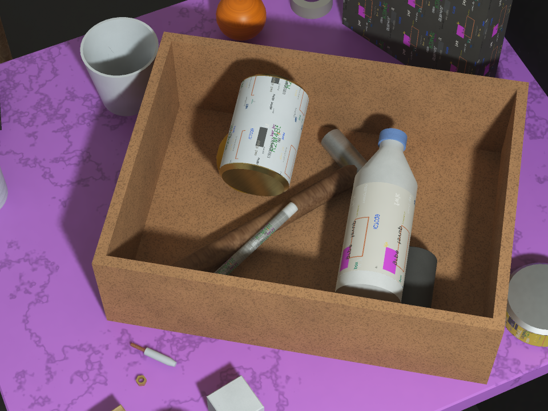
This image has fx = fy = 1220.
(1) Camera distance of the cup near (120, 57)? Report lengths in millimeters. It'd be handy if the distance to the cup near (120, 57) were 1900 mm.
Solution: The depth is 1441 mm.
